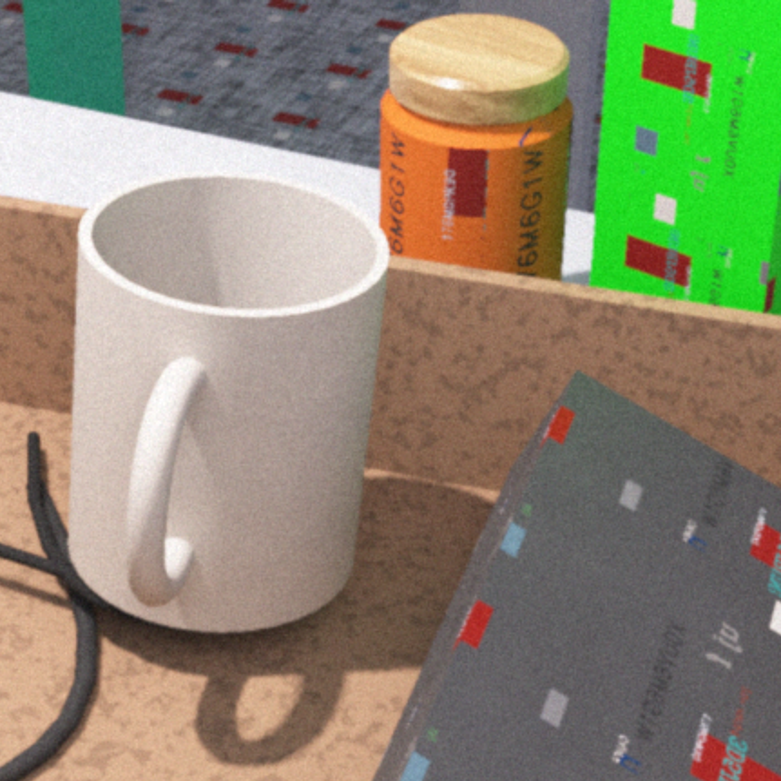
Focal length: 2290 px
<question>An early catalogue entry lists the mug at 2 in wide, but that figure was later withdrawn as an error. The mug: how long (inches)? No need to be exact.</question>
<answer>The longest visible dimension of the mug is 5 in.</answer>
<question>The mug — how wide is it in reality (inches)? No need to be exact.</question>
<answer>Measured across, the mug comes to 3 in.</answer>
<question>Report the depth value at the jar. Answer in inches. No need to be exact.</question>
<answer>The jar has a depth from the camera of 27 in.</answer>
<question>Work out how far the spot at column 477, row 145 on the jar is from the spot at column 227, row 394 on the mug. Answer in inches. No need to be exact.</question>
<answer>As the crow flies, the spot at column 477, row 145 on the jar to the spot at column 227, row 394 on the mug is 6 in.</answer>
